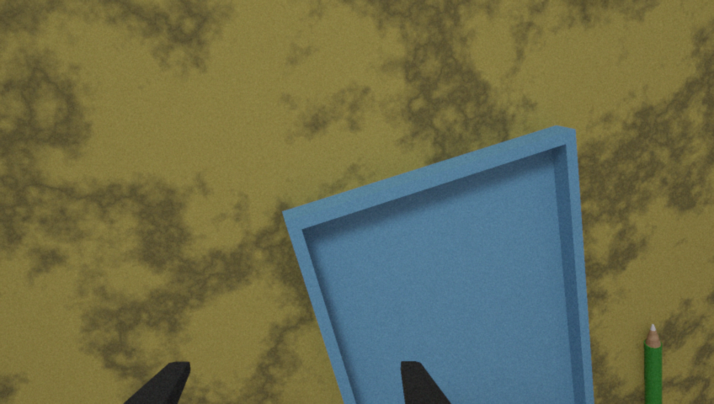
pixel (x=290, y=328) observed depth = 0.212 metres
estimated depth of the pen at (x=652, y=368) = 0.272 metres
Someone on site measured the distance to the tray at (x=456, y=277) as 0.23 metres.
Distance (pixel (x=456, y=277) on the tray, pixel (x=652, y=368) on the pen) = 0.157 metres
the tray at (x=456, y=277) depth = 0.23 metres
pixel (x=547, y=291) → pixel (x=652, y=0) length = 0.154 metres
